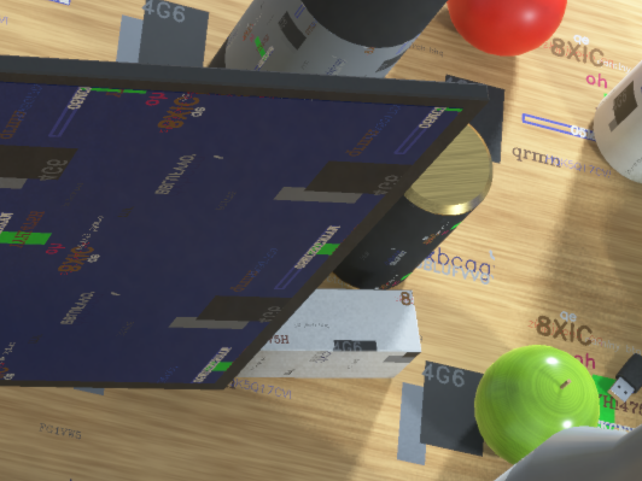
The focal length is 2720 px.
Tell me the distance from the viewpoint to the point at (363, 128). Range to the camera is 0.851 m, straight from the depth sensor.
0.851 m.
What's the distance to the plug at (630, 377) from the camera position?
1.196 m.
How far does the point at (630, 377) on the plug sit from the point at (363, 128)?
0.378 m.
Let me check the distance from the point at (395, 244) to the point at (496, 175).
0.109 m.
